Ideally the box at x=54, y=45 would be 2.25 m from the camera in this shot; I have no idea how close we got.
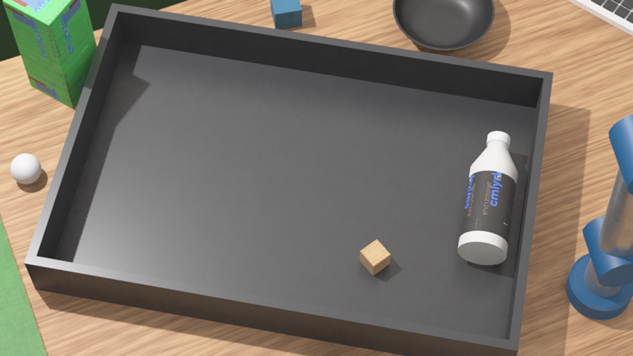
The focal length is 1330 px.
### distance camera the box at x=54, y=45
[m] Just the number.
1.68

